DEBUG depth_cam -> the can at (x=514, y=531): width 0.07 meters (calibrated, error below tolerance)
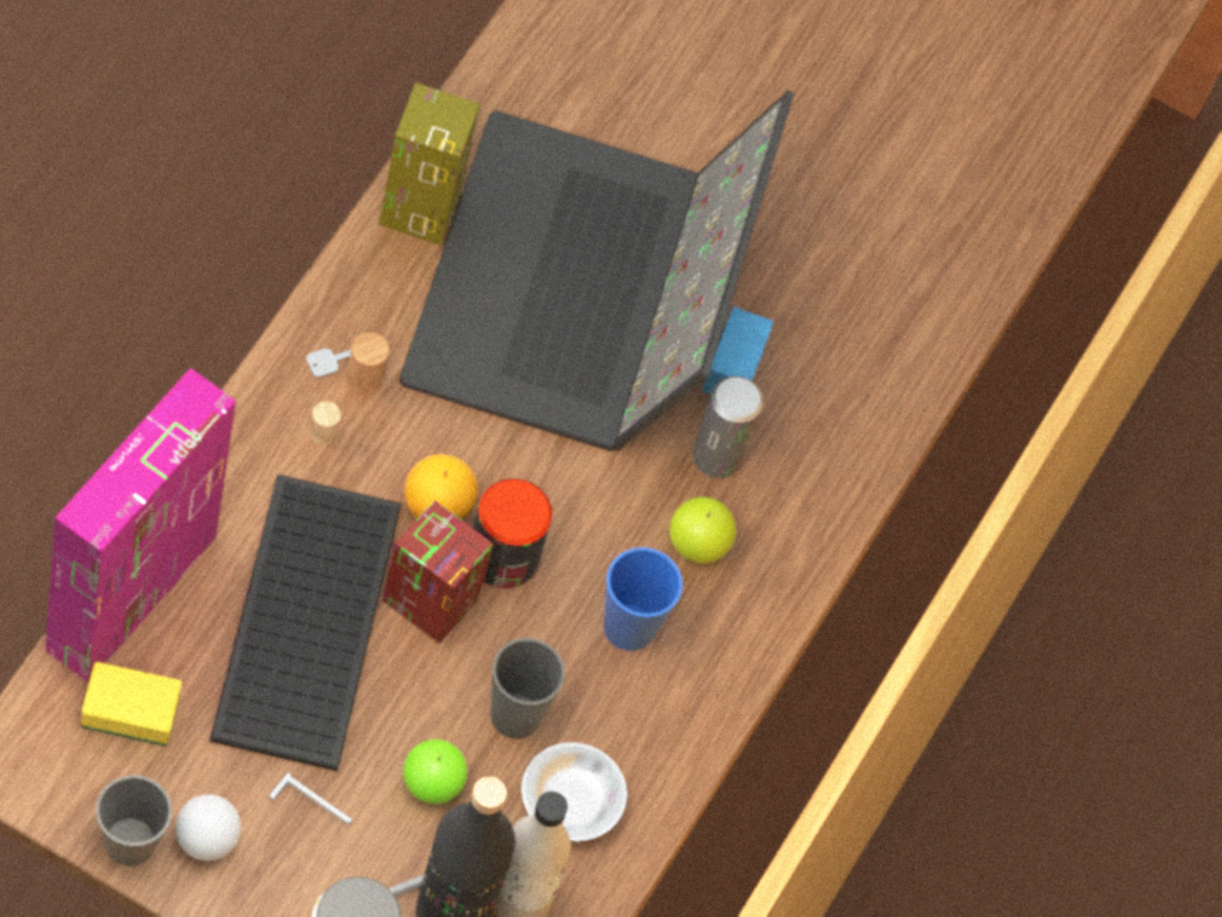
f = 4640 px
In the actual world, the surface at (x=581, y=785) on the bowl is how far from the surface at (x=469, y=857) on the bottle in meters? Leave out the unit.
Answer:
0.29
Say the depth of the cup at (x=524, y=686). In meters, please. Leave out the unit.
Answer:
4.57
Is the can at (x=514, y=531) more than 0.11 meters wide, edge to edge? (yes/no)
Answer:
No.
